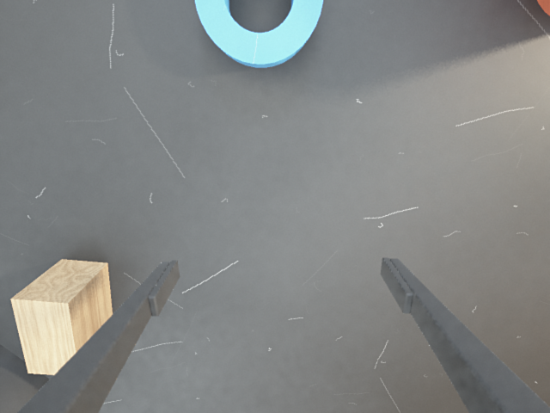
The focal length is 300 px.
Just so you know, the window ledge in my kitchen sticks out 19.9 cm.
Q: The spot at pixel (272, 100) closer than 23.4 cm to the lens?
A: Yes.
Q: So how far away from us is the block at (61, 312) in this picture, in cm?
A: Relative to the camera, the block at (61, 312) sits at a depth of 16.4 cm.
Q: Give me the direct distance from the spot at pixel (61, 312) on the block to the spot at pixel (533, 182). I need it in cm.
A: The distance from the spot at pixel (61, 312) on the block to the spot at pixel (533, 182) is 28.9 cm.
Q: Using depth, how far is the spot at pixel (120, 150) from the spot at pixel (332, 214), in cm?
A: The spot at pixel (120, 150) and the spot at pixel (332, 214) are 13.4 cm apart.
